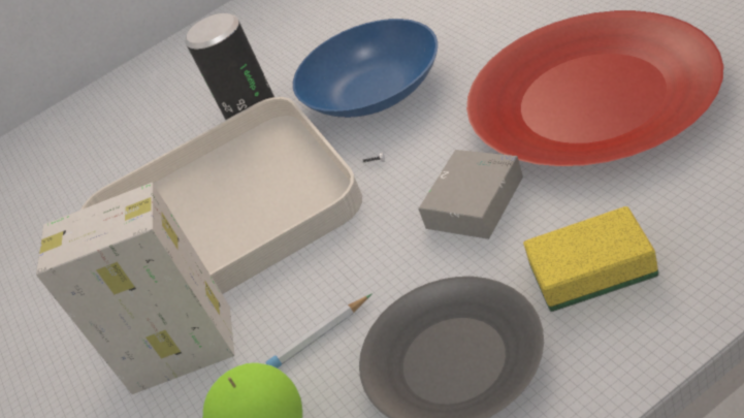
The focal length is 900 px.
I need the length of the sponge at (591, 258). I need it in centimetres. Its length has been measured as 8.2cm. 8.2
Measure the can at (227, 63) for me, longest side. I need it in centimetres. 9.9
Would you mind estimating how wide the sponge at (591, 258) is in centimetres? 5.5
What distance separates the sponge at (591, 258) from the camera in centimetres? 62.8
